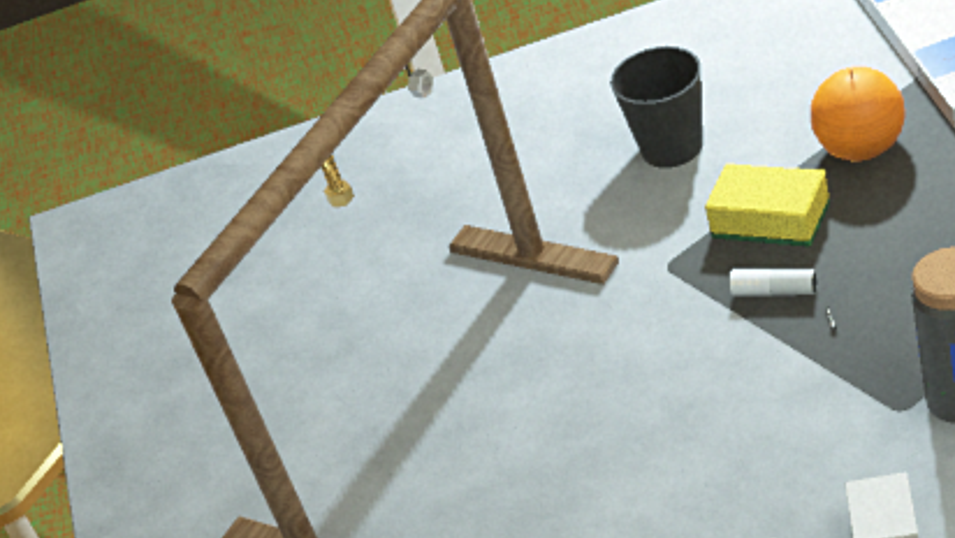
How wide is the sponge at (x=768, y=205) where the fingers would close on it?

roughly 7 cm

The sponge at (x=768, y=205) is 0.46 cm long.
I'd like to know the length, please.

Roughly 10 cm. The 0.46 cm figure must have the wrong number or unit.

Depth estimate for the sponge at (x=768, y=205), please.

roughly 183 cm

